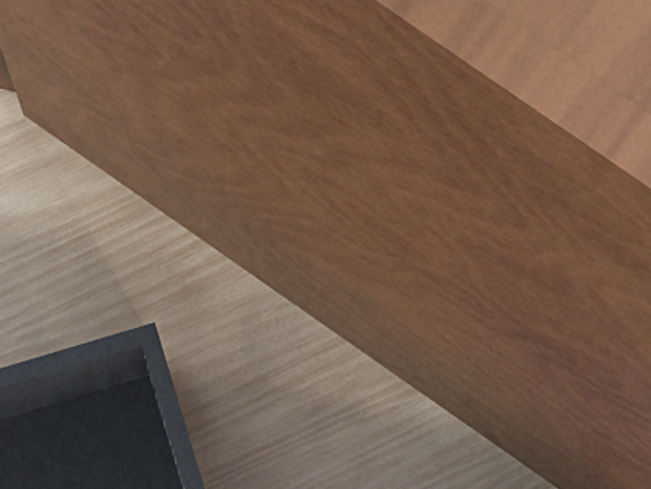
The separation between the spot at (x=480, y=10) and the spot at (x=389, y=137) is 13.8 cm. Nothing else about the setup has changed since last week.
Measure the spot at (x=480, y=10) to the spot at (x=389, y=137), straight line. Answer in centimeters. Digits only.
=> 13.8
